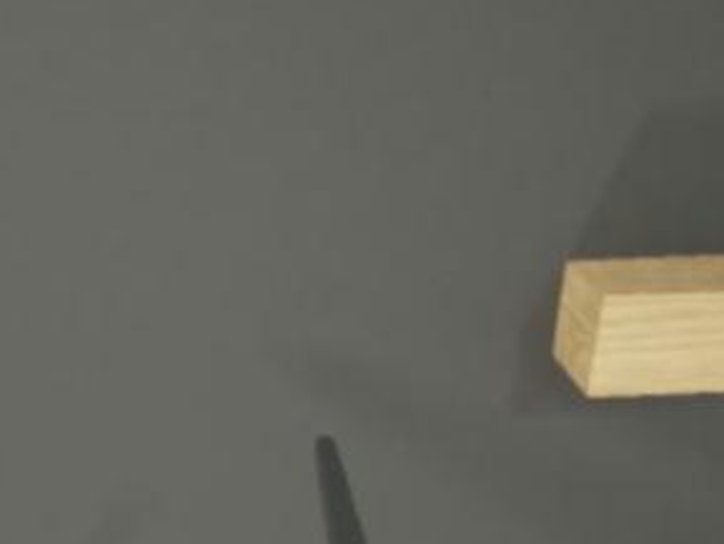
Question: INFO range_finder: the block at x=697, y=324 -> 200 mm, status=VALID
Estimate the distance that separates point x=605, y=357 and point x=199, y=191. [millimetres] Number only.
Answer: 104

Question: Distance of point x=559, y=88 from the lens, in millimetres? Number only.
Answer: 188

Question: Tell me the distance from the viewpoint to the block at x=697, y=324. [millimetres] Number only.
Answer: 200

